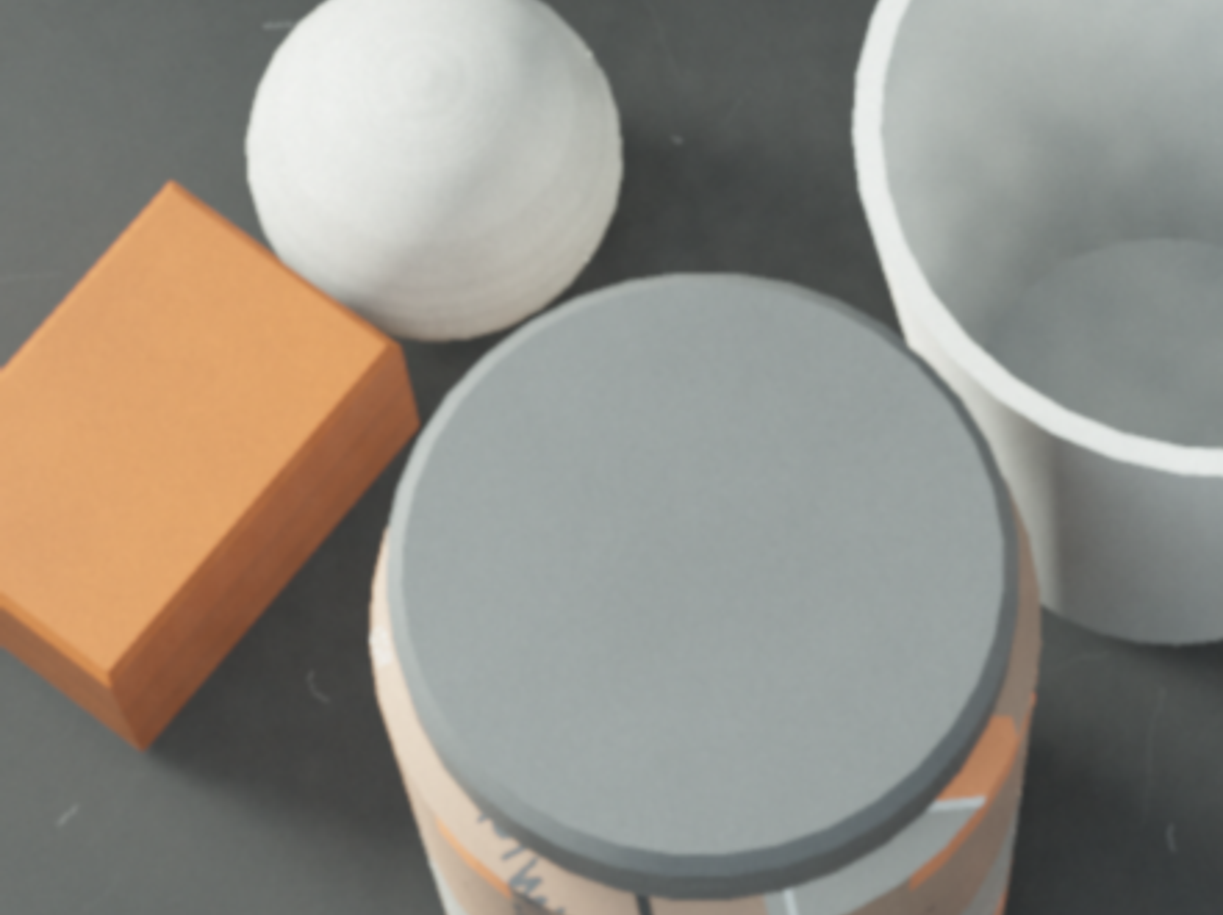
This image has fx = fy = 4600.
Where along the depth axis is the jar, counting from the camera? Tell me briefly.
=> Around 0.512 m.
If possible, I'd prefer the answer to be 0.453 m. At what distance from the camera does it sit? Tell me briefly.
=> The jar sits about 0.512 m away.
